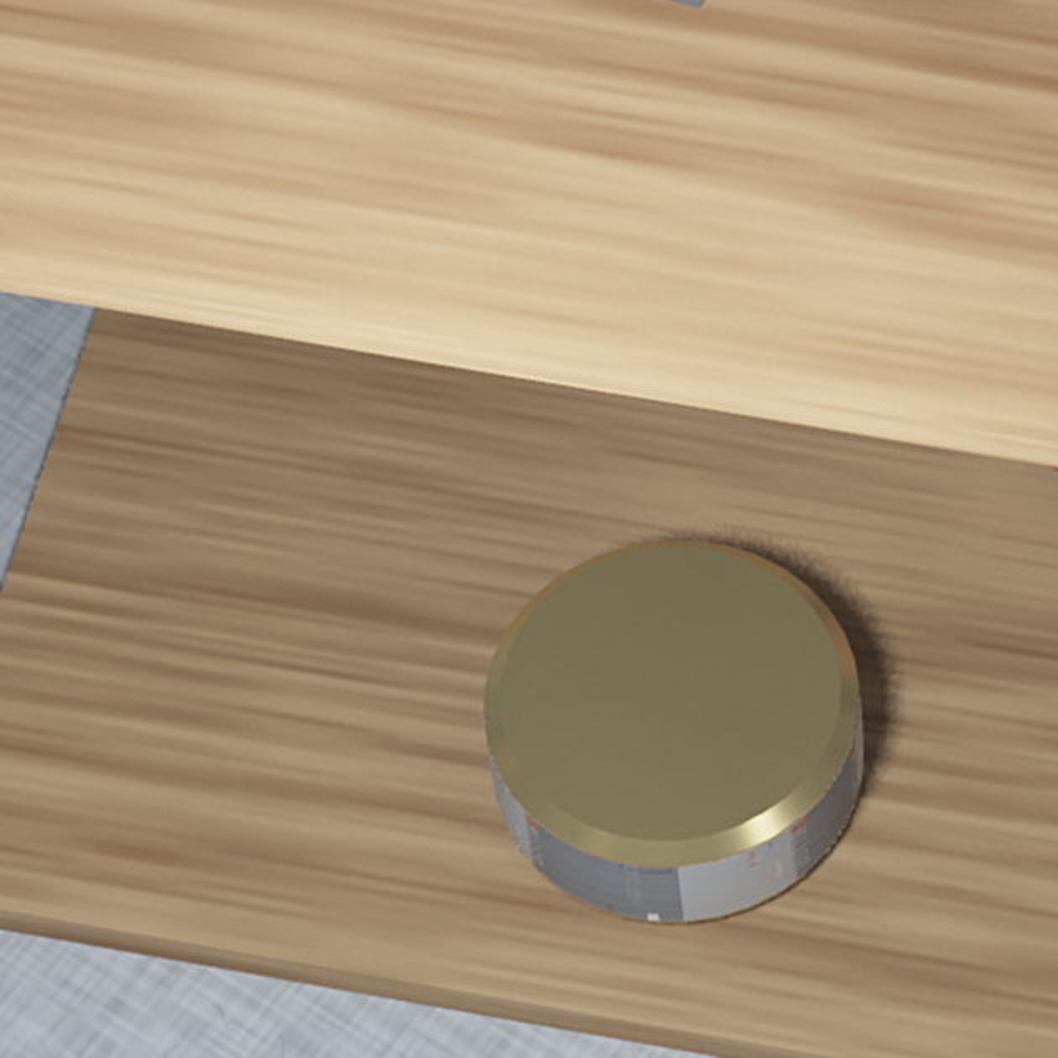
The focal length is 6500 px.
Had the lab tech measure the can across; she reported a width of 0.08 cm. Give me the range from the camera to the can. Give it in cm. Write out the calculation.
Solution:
0.08 cm can't be right, so I'll go by the picture.
Real size ≈ 8.4 cm
Edges: (486, 731), (862, 731)
Size in pixels = 862 - 486 = 376 px
Depth = focal length × real size / size in pixels = 6500 × 8.4 / 376 = 145.2 cm
